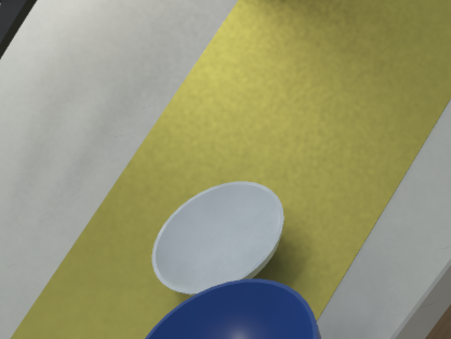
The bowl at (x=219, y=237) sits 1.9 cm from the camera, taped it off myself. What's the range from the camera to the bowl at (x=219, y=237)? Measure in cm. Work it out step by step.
1.9 cm can't be right, so I'll go by the picture.
Real size ~ 10.2 cm
Opposite edges: (153, 255), (283, 218)
Apparent size = sqrt((283 - 153)**2 + (255 - 218)**2) = 135 px
Focal length ~ 2640 px
Distance = focal length * real size / apparent size = 2640 * 10.2 / 135 = 199.5 cm
